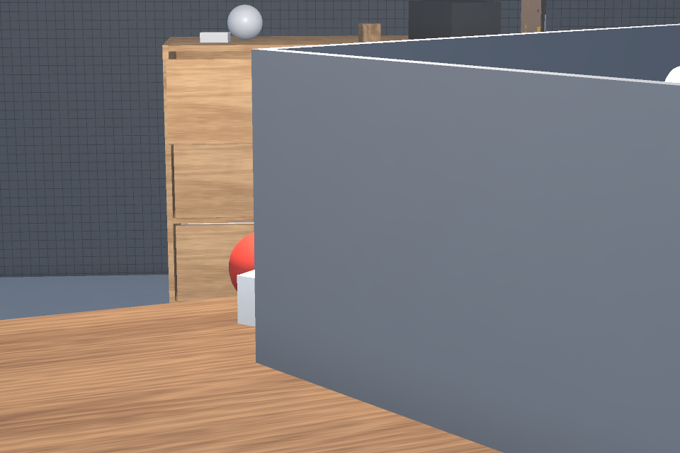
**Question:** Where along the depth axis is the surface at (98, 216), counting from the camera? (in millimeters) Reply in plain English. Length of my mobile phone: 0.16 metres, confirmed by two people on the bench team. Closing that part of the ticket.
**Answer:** About 4155 millimeters from the camera.

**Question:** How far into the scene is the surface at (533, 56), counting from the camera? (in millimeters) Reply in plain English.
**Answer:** I'd say 1096 millimeters.

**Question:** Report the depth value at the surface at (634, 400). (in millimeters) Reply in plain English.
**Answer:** Somewhere near 717 millimeters.

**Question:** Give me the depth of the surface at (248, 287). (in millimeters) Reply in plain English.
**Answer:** About 1060 millimeters from the camera.

